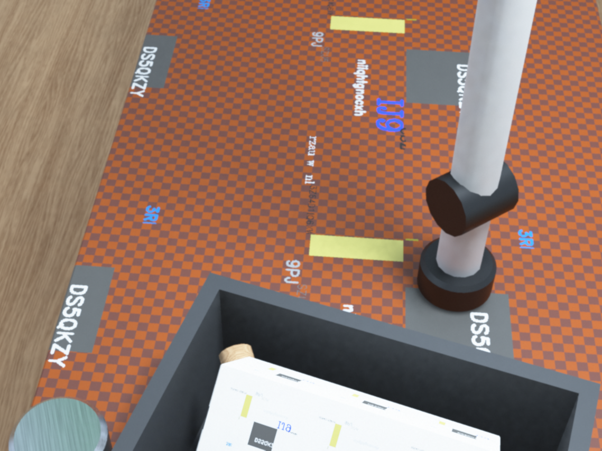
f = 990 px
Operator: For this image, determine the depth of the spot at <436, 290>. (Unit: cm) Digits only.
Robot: 88.4
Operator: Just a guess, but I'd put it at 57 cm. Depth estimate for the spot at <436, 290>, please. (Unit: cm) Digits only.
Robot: 88.4
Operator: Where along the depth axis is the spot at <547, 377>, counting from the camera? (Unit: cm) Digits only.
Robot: 70.6
